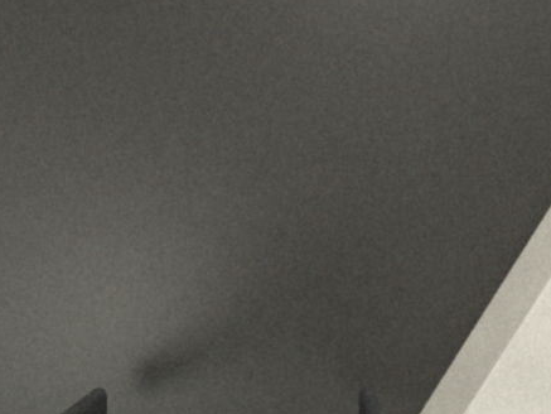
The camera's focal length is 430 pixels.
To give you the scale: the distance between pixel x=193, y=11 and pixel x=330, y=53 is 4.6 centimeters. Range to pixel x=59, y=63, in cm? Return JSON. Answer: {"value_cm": 14.7}
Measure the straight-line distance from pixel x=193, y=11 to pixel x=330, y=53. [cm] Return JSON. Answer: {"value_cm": 4.6}
